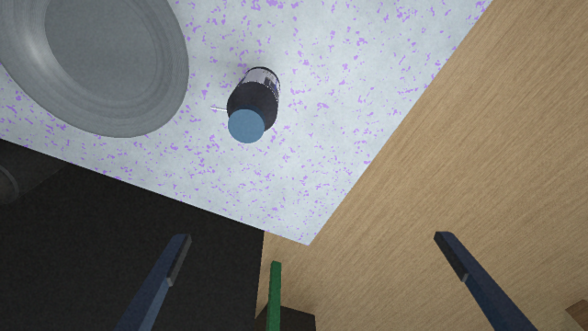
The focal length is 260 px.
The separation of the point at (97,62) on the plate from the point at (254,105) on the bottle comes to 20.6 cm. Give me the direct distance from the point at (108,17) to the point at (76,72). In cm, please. 7.4
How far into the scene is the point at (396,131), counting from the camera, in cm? 117.2
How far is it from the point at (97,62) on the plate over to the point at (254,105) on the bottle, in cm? 20.6
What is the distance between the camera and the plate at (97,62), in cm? 27.9
